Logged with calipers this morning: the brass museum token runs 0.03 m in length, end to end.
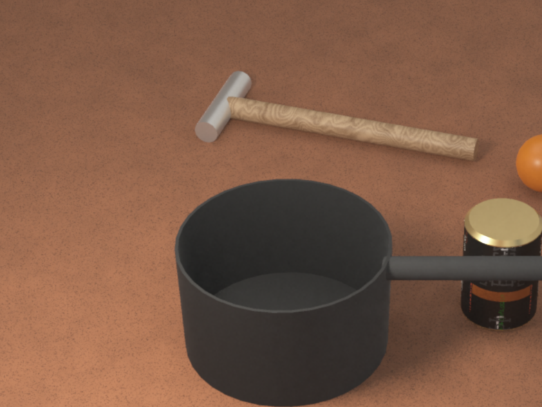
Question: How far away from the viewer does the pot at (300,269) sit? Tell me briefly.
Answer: The pot at (300,269) sits about 1.71 m away.

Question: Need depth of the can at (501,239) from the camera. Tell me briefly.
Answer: Roughly 1.58 m.

